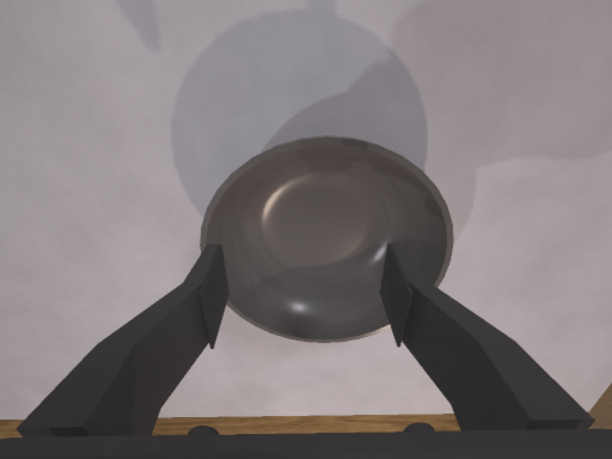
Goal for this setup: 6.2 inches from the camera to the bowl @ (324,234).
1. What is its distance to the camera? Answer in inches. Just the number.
7.5
